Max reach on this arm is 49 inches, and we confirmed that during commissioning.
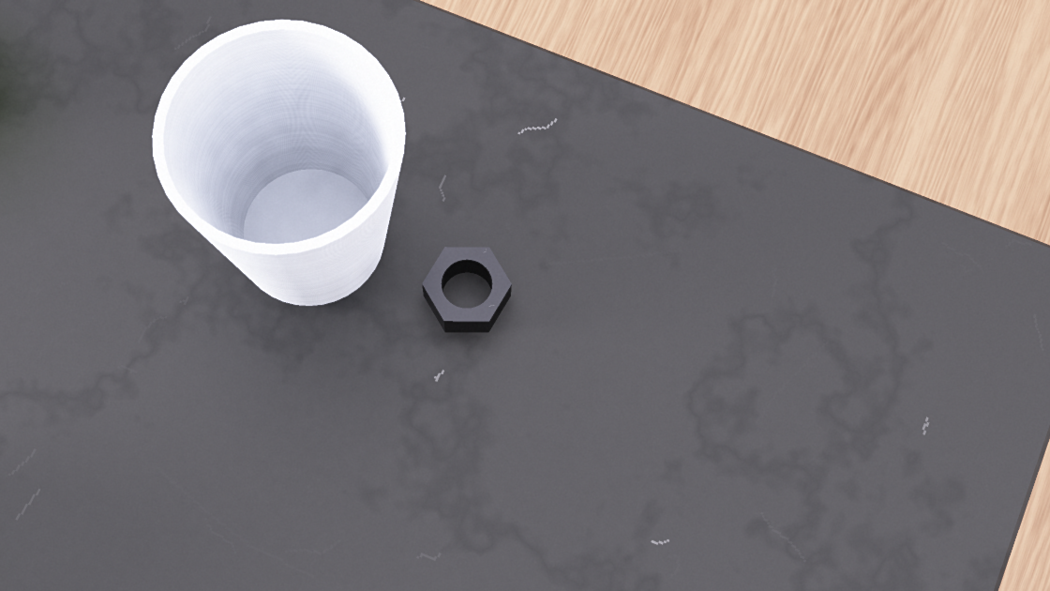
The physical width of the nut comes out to 1.1 inches.
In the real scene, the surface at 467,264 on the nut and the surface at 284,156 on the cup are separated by 2.8 inches, point to point.
